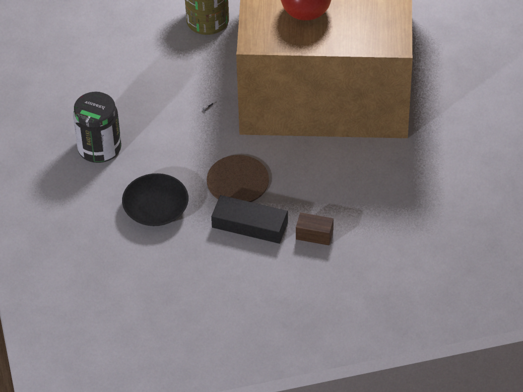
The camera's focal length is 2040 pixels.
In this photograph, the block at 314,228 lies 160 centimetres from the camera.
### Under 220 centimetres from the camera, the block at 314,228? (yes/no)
yes

